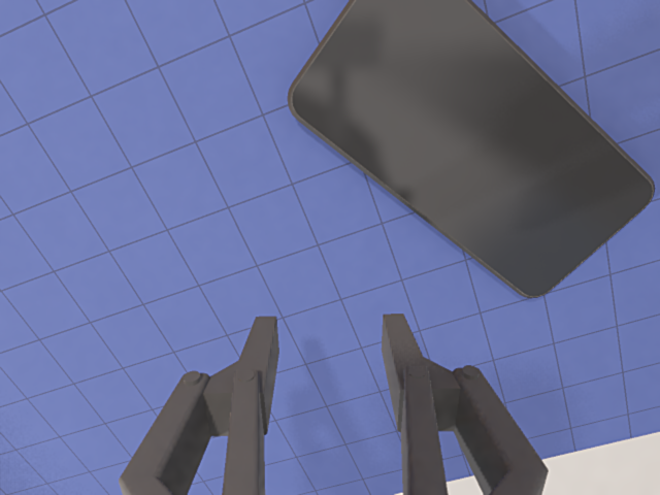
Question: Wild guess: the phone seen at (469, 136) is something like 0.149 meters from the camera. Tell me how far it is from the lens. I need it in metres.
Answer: around 0.167 meters

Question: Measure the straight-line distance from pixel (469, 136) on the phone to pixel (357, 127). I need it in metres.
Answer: around 0.043 meters

